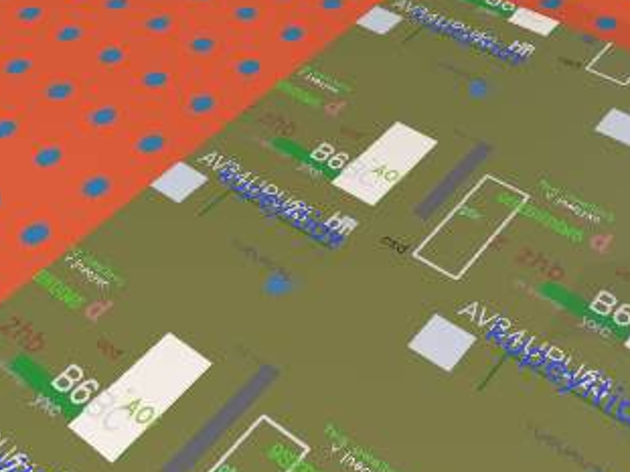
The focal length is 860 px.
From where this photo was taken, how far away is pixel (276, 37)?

0.289 m

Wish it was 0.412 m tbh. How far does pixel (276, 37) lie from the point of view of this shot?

0.289 m

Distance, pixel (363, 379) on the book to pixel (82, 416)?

0.059 m

